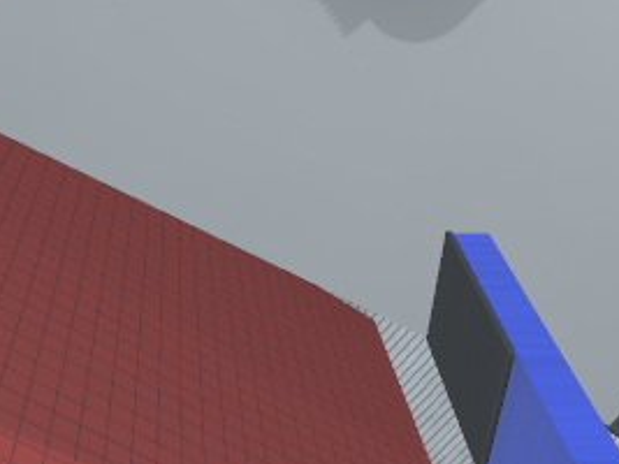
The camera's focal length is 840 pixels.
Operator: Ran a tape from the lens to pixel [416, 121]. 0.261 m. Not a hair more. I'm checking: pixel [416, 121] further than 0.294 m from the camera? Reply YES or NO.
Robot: NO.
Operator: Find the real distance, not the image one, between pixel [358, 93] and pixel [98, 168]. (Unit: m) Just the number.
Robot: 0.082
